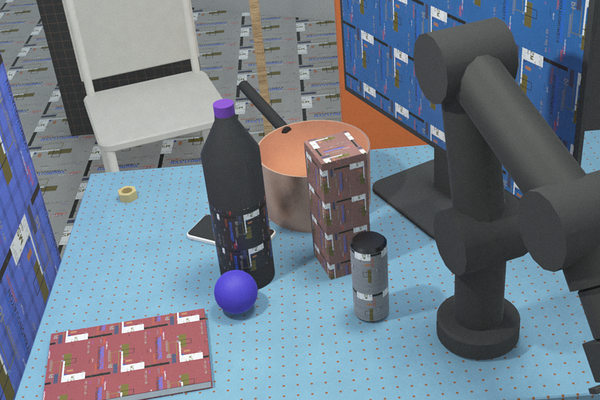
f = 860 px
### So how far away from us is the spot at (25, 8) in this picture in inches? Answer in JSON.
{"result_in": 204.6}

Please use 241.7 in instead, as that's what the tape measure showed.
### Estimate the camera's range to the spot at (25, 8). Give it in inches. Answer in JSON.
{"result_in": 241.7}

